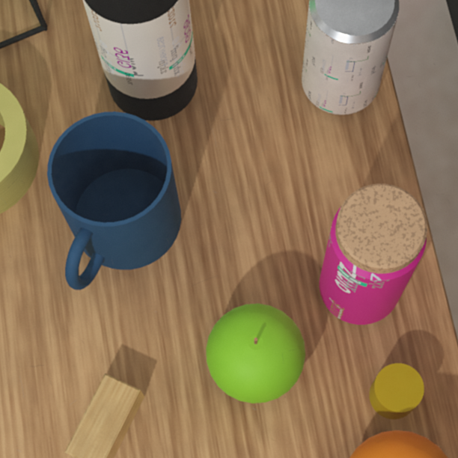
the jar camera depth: 0.629 metres
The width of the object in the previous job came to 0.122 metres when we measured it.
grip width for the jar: 0.06 metres
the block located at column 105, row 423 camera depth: 0.713 metres
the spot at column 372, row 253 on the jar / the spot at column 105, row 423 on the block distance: 0.236 metres
